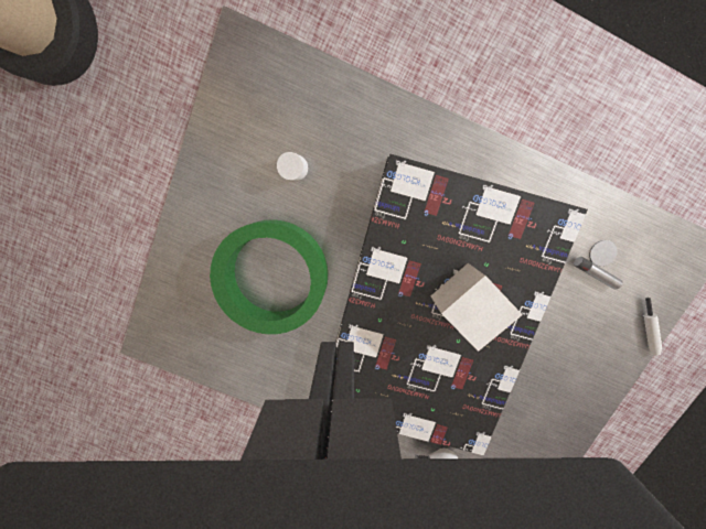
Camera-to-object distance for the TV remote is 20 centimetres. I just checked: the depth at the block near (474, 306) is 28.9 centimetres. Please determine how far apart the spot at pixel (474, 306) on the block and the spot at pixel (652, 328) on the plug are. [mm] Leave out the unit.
229

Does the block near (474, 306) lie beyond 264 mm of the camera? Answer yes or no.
yes

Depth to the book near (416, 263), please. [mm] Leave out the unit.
331

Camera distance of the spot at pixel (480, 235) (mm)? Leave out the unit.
323

